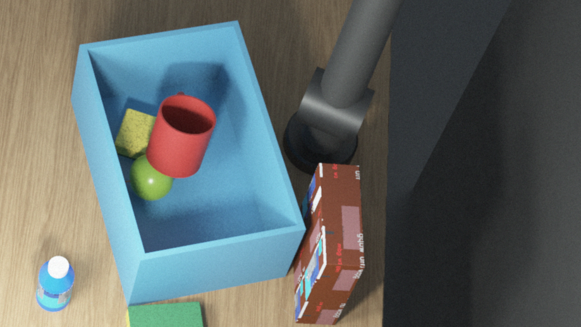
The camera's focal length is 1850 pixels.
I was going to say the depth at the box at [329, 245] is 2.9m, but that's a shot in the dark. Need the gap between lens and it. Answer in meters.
2.74m.

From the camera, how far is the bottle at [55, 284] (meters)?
2.77m.

